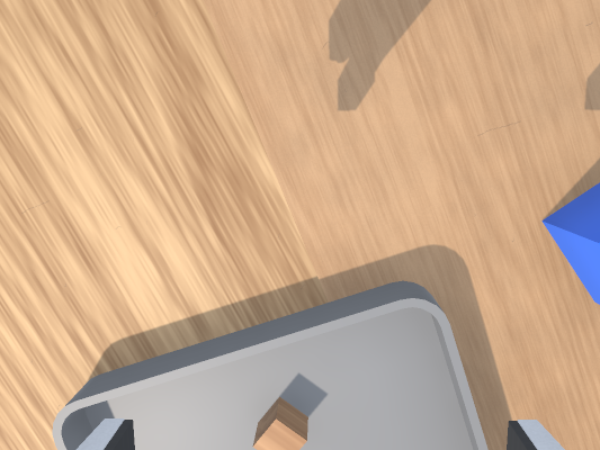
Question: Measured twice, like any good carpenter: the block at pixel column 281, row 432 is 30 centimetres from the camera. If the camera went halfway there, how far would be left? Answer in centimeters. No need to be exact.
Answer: 15 centimetres

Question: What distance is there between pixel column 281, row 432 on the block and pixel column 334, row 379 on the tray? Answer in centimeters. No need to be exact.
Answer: 5 centimetres

